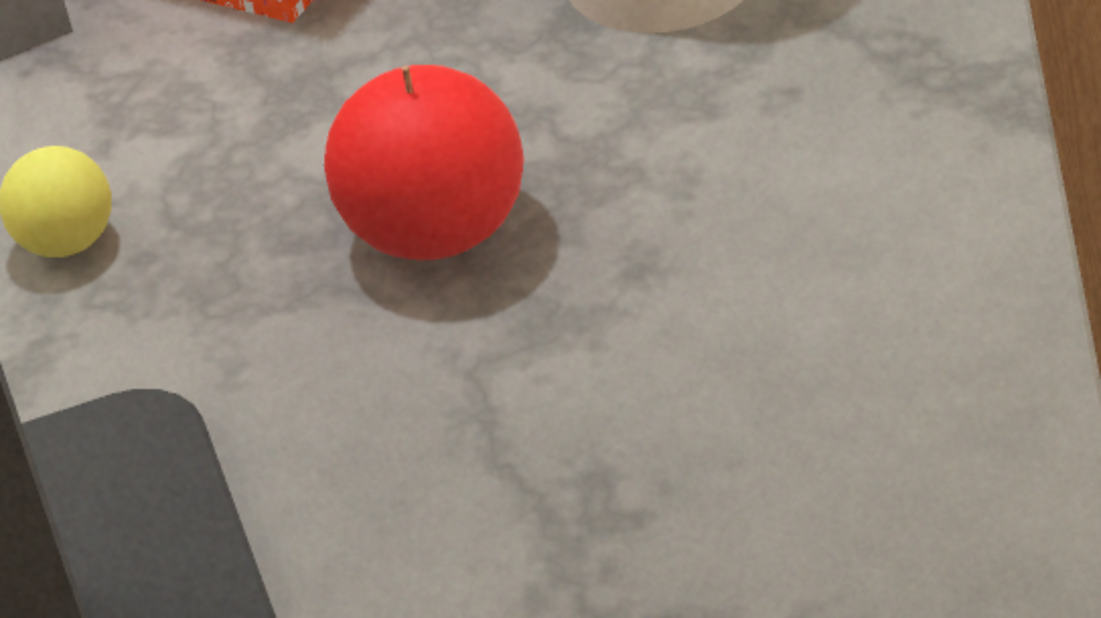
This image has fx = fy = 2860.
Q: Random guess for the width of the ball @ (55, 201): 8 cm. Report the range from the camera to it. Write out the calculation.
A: Physical size ≈ 3.8 cm
Opposite edges: (1, 201), (110, 201)
Size in pixels = 110 - 1 = 109 px
Distance from the camera = focal length · physical size / size in pixels = 2860 · 3.8 / 109 = 99.7 cm
